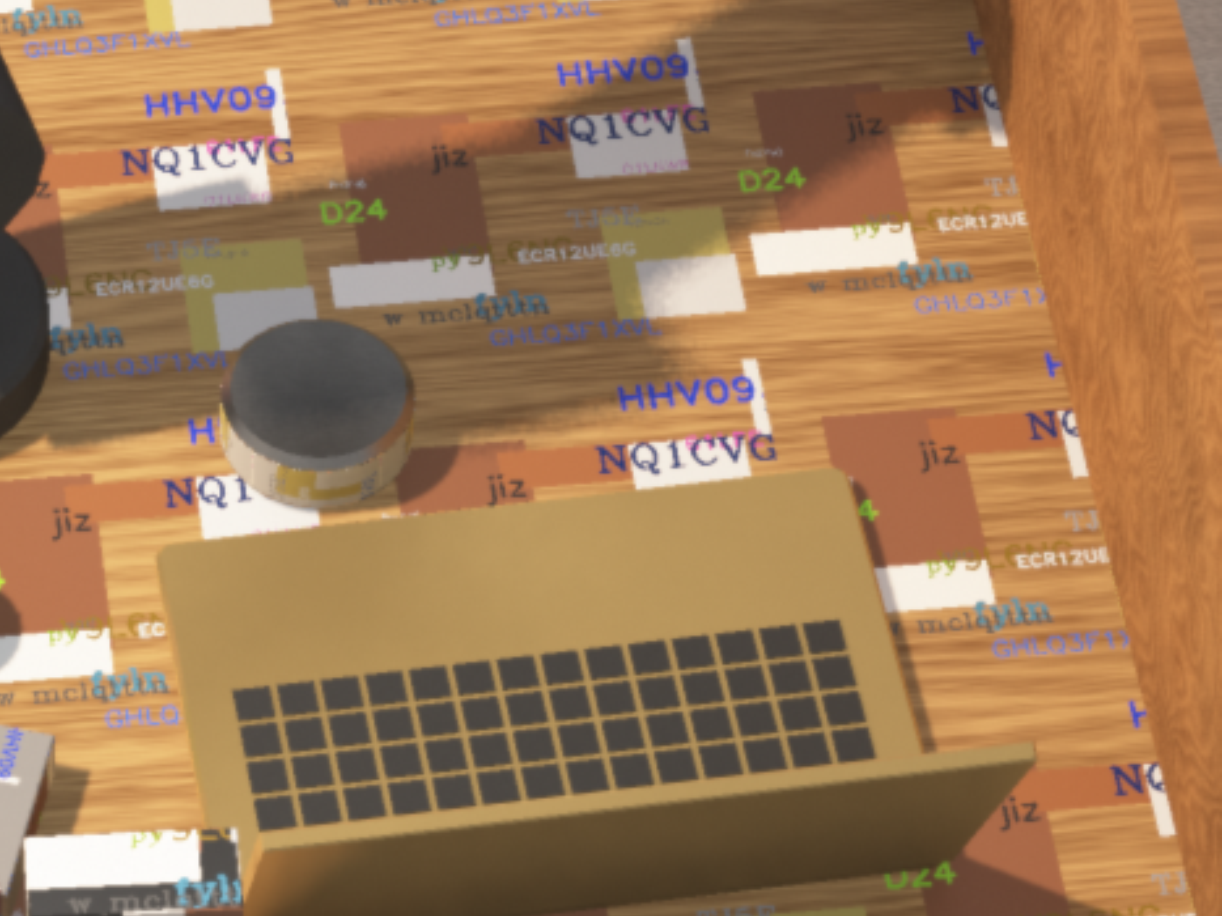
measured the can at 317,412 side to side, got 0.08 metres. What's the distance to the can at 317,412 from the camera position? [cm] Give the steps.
Physical span = 8.0 cm (as stated)
Edge pixels: (221, 413), (414, 413)
Span in pixels = 414 - 221 = 193 px
Focal length ≈ 6620 px
Depth = focal length · physical span / span in pixels = 6620 · 8.0 / 193 = 274.4 cm
